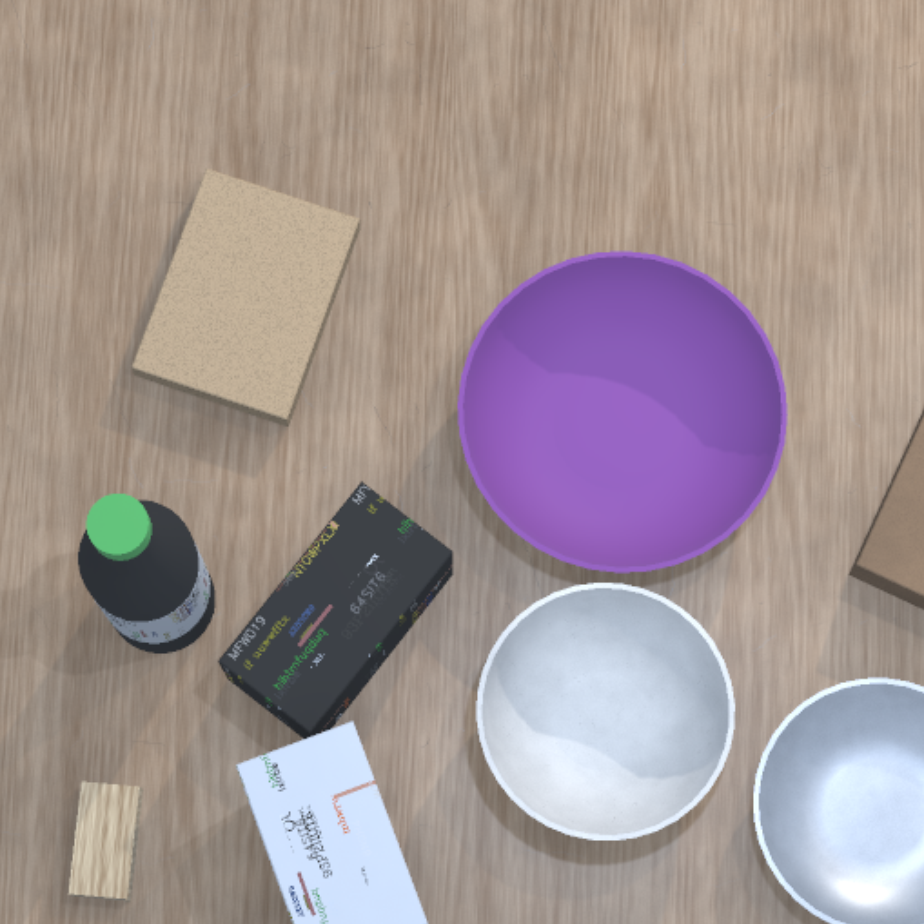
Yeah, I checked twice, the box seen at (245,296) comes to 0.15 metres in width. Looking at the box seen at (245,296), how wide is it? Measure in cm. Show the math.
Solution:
Physical size ~ 15.0 cm (your figure)
There's nothing to calculate: the width is 15.0 cm.
